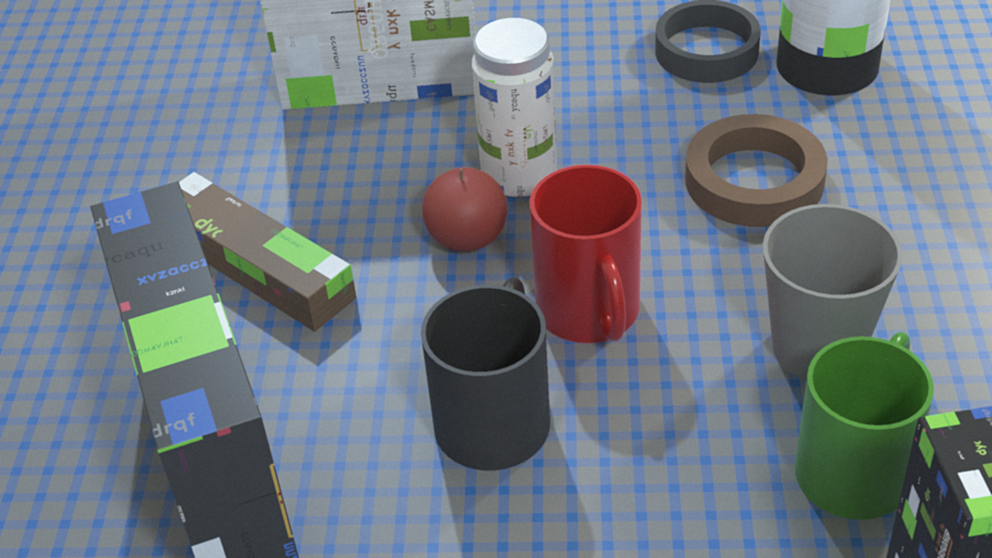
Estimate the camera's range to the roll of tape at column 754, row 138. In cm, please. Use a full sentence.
Relative to the camera, the roll of tape at column 754, row 138 sits at a depth of 118 cm.
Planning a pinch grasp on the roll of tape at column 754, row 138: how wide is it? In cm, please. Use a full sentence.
The roll of tape at column 754, row 138 has a width of 10.9 cm.
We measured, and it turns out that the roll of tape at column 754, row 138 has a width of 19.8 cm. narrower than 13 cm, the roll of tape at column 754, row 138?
Nope.
